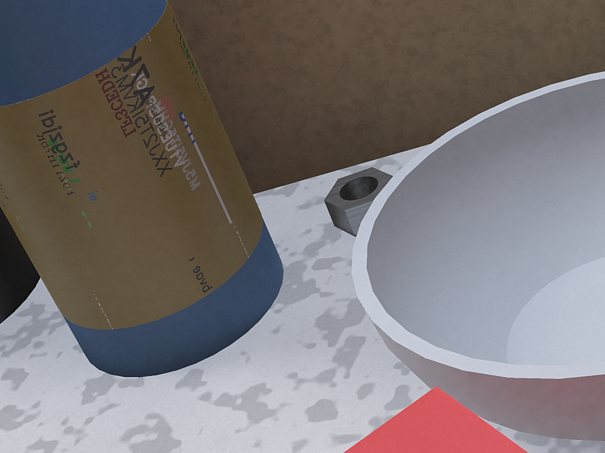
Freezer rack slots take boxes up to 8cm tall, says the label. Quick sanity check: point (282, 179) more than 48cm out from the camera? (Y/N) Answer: N
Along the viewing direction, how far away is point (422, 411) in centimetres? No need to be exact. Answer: About 16cm
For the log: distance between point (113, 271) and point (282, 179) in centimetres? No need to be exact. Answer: About 8cm
